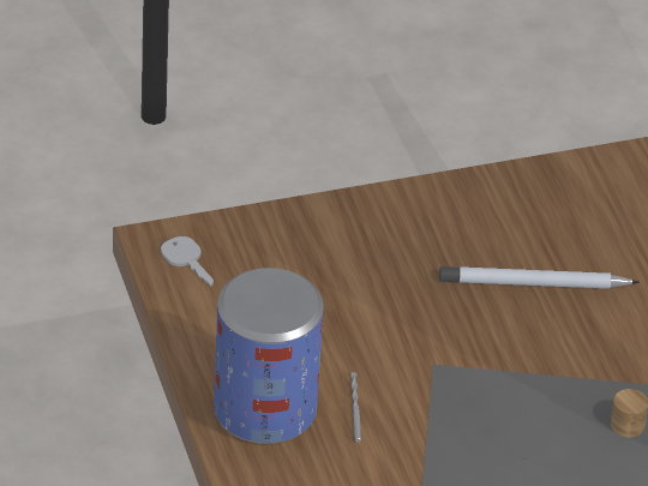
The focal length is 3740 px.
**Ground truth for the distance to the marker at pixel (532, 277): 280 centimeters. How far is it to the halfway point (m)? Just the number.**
1.4

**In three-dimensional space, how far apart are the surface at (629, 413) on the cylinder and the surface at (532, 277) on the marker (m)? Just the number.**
0.17

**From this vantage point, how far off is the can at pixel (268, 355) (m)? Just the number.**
2.61

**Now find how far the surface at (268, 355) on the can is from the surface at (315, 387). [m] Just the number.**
0.07

